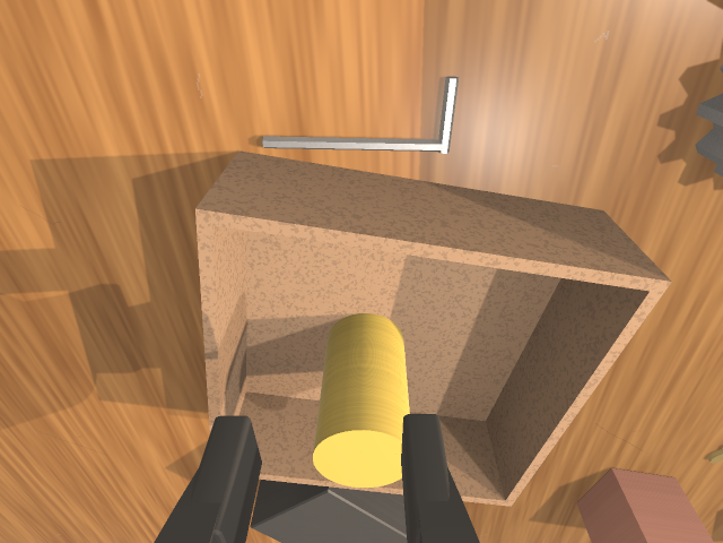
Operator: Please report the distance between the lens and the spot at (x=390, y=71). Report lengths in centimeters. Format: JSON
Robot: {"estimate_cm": 13.5}
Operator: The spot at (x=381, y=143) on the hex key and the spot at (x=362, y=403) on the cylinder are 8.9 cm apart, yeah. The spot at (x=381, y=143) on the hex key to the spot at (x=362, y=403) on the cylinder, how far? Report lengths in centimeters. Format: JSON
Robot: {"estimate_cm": 8.9}
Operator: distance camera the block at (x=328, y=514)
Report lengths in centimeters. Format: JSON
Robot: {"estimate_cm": 21.9}
